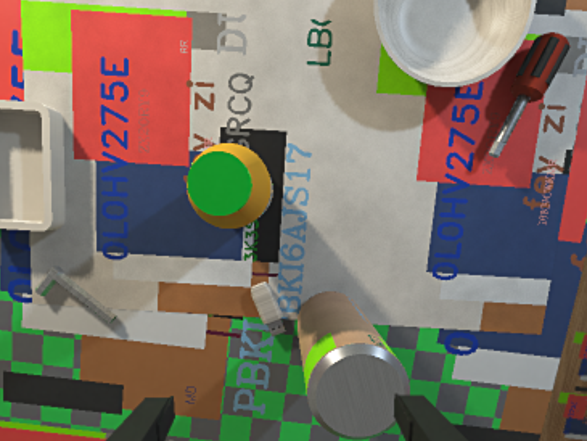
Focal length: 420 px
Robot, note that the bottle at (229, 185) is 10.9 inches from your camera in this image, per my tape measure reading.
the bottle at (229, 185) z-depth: 10.9 inches
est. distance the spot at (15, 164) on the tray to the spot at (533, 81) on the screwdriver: 20.7 inches
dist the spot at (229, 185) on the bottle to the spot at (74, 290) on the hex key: 10.8 inches
